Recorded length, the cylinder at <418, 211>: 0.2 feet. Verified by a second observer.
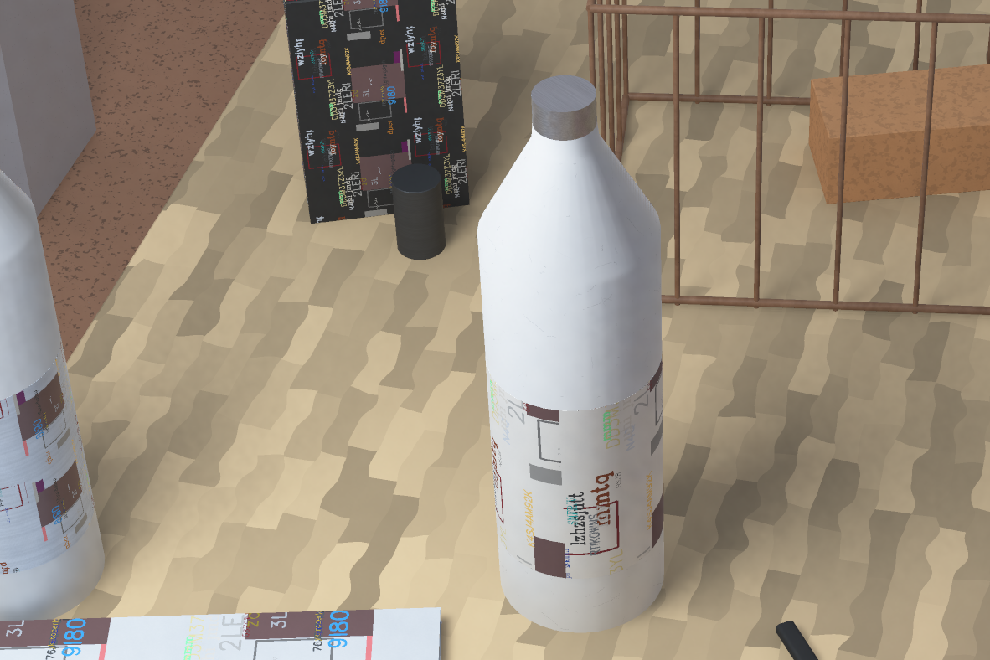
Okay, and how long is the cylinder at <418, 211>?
0.2 feet, as you mentioned.

